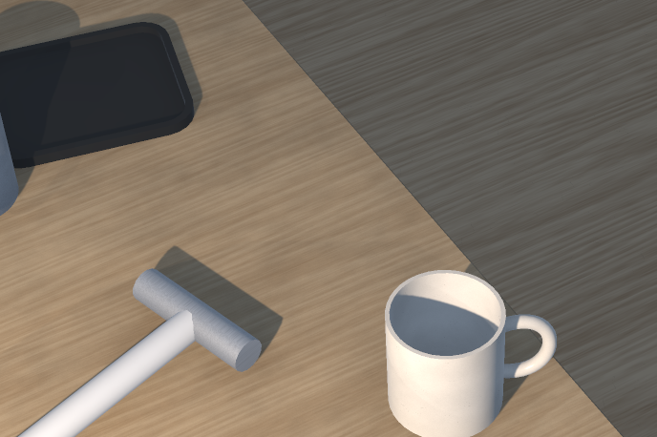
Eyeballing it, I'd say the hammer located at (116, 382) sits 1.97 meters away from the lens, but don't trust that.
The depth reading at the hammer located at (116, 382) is 1.15 meters.
